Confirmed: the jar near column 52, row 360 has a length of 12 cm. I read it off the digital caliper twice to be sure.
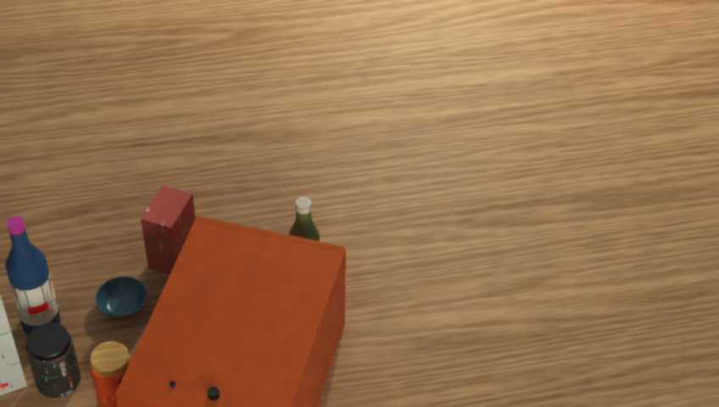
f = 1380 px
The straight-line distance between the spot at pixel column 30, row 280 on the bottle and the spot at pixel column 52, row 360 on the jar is 13 cm.
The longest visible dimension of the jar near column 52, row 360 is 12 cm.
